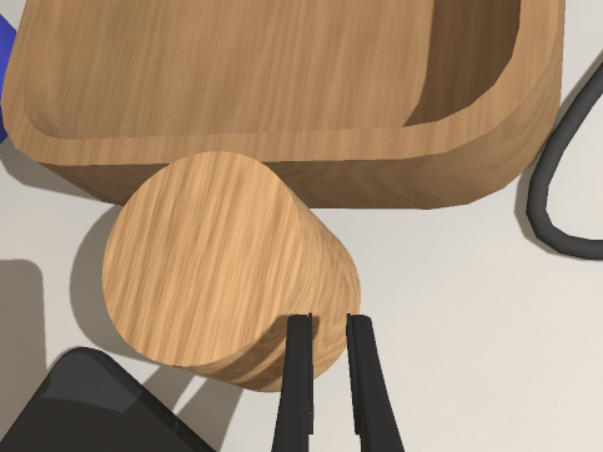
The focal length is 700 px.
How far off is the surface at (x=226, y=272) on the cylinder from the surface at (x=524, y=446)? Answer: That's roughly 7.8 cm.
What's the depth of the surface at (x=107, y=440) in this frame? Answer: It's 18.6 cm away.
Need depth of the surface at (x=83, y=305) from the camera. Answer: 21.5 cm or so.
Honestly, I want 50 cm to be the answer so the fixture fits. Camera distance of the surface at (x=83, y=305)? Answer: The depth is 21.5 cm.
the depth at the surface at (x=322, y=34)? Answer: Looks like 21.3 cm.
